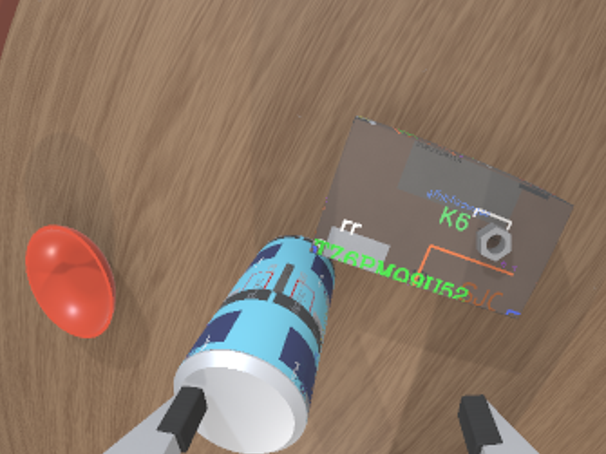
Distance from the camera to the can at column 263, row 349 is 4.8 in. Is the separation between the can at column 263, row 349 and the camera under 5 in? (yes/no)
yes

